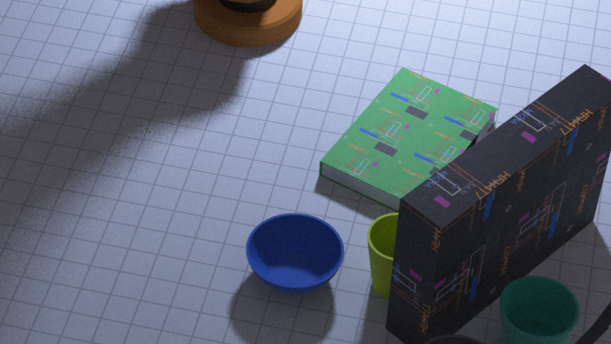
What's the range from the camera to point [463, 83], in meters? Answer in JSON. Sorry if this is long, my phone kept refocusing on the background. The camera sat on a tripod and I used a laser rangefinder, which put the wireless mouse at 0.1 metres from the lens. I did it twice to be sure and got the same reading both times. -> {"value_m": 1.94}
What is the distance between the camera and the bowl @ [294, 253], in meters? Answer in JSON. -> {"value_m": 1.73}
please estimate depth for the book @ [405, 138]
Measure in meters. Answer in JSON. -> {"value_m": 1.84}
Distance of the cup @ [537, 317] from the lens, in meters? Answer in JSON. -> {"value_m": 1.66}
